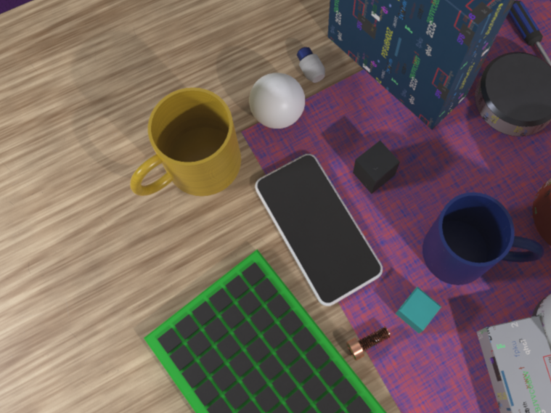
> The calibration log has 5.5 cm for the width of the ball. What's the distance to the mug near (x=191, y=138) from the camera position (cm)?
72.6 cm.
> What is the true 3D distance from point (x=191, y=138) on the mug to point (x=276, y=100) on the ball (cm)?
It comes to 10.6 cm.
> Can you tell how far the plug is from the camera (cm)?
It's 74.1 cm away.
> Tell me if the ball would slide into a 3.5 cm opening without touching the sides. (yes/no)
no
